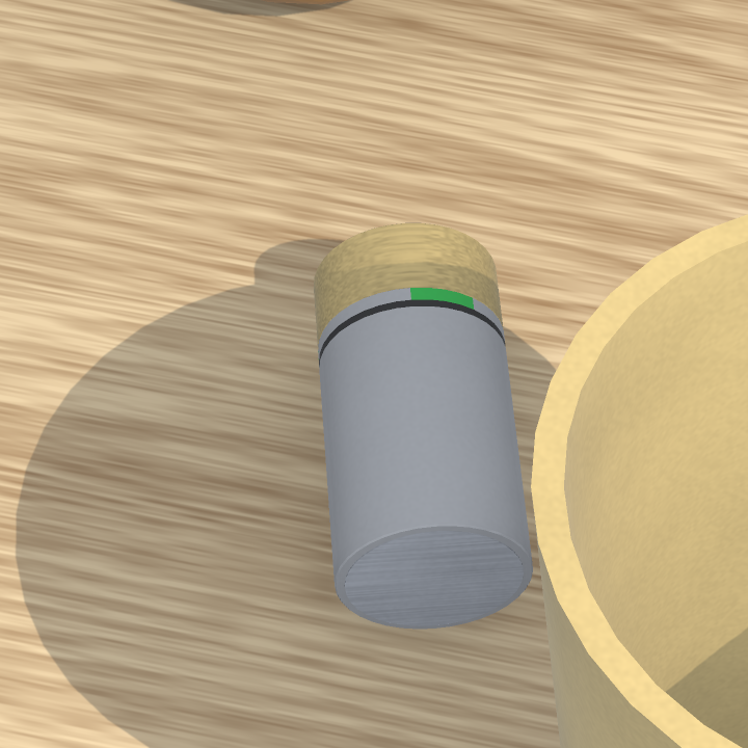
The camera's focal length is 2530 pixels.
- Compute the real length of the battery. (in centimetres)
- about 5.5 cm
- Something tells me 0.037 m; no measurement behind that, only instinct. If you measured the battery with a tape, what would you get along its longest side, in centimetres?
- about 5.5 cm
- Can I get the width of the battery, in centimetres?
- about 2.5 cm
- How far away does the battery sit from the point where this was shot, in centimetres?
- about 32.8 cm
